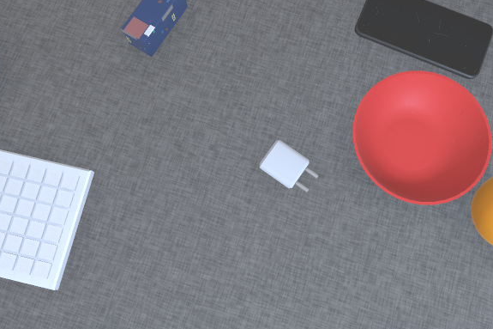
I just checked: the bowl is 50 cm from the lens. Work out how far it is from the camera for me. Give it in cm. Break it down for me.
Distance = 50.0 cm (your figure)
There's nothing to calculate: the depth is 50.0 cm.
